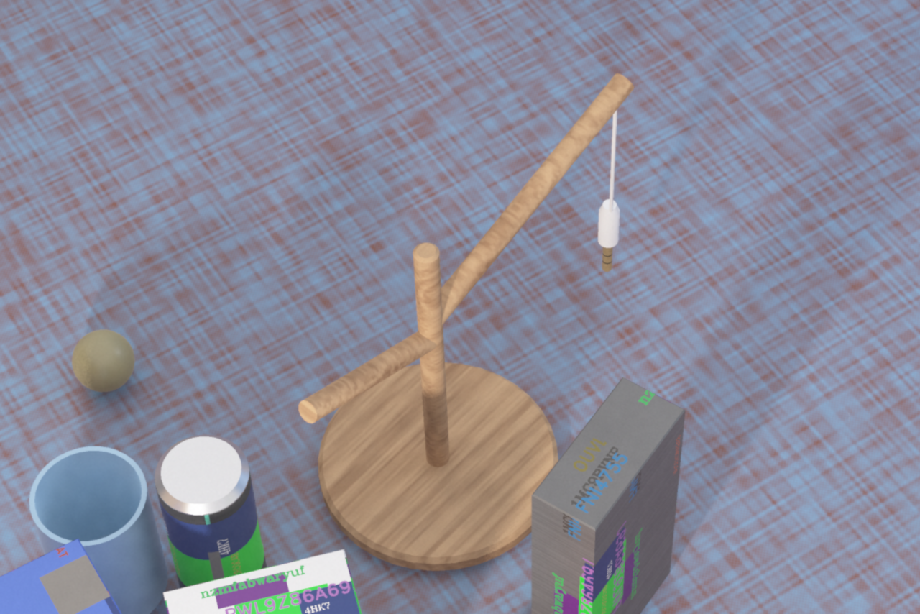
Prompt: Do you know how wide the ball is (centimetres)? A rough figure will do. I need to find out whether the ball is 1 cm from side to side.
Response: 4 cm

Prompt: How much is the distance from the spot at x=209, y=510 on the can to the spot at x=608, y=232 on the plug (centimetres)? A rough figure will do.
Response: 33 cm

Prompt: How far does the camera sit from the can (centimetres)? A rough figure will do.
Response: 128 cm

